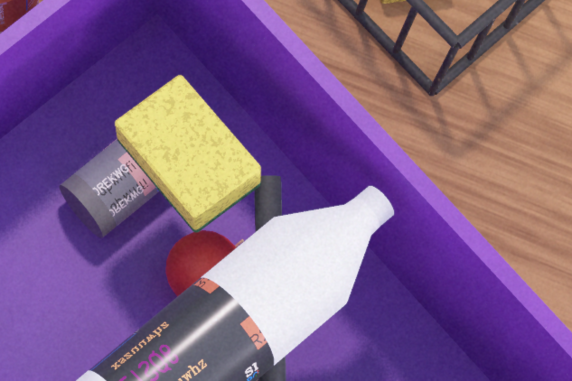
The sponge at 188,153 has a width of 7 cm.
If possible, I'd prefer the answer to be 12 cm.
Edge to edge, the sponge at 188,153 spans 7 cm.
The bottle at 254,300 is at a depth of 168 cm.
